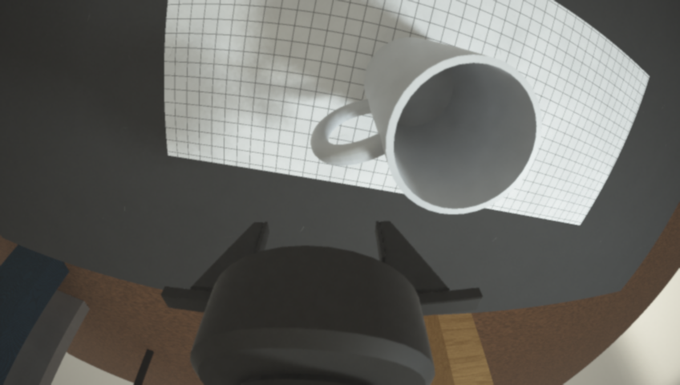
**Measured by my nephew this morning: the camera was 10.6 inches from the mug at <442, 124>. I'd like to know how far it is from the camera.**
10.6 inches

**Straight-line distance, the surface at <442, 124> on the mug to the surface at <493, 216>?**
7 inches

